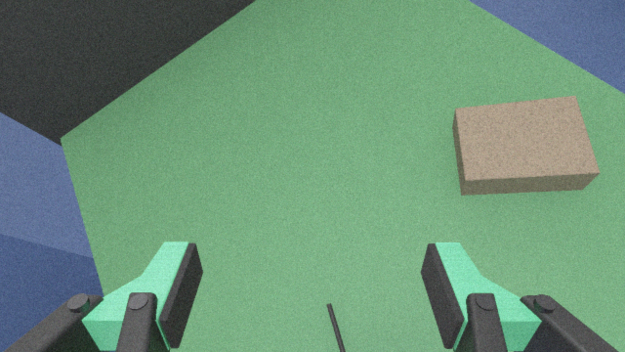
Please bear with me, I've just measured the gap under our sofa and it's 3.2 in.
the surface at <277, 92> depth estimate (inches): 20.5
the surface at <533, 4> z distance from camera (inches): 59.7
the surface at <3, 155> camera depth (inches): 80.8
